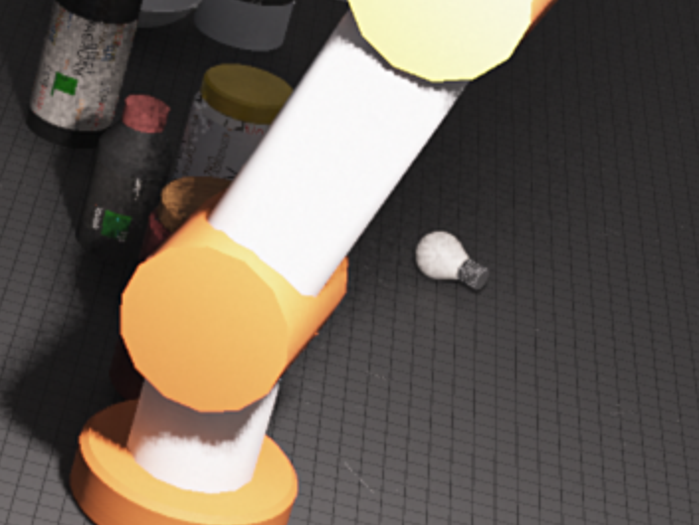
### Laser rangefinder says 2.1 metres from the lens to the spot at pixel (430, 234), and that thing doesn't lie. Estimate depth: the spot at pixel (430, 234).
2.1 metres from the camera.

